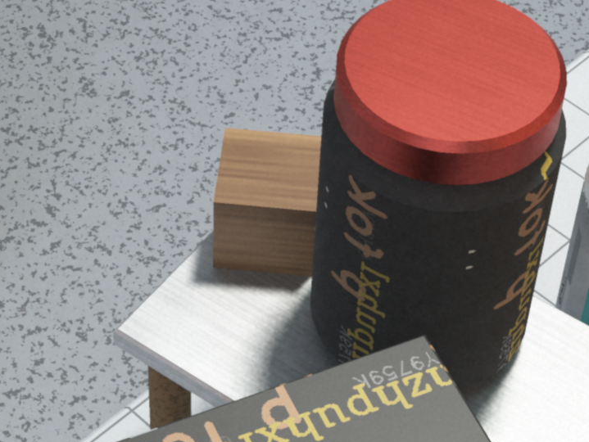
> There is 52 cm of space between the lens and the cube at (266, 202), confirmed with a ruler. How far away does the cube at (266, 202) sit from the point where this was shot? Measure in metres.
0.52 m
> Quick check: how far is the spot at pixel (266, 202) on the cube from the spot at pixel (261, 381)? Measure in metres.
around 0.05 m
